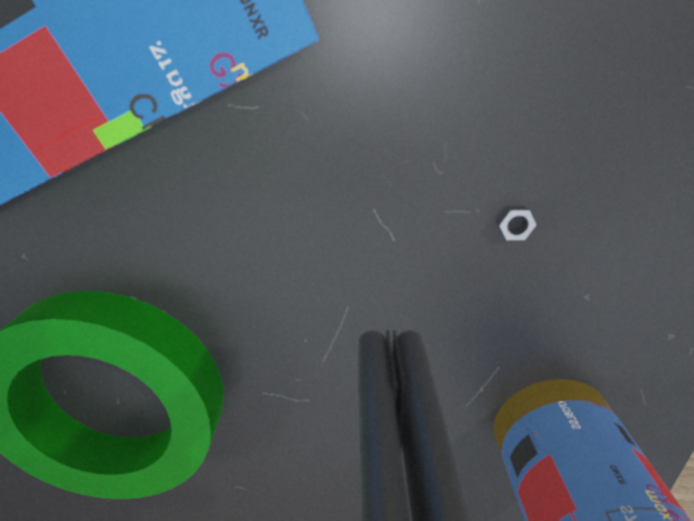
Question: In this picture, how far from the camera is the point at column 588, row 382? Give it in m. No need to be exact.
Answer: 0.22 m

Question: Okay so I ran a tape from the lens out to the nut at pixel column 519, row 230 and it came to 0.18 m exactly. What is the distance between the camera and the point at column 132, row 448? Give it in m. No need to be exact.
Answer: 0.23 m

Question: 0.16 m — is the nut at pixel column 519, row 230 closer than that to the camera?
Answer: No

